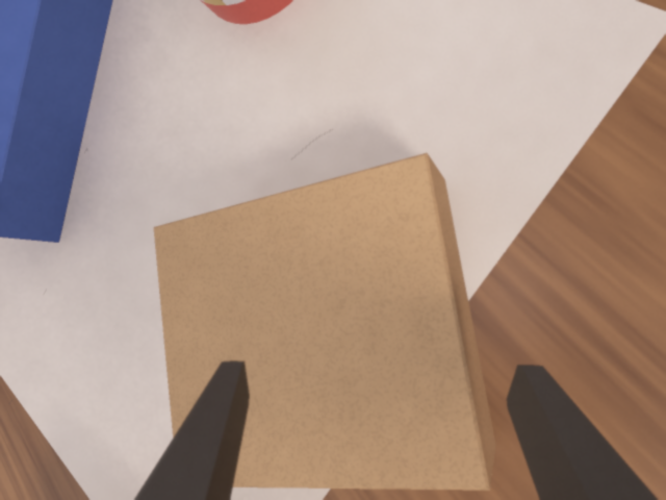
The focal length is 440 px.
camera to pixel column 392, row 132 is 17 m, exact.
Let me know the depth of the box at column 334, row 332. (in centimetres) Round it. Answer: 13 centimeters
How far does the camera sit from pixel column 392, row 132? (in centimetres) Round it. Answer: Roughly 17 centimeters. The 17 m figure must have the wrong number or unit.
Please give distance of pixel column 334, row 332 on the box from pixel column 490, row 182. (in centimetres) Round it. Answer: 8 centimeters
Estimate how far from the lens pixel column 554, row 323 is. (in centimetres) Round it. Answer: 14 centimeters
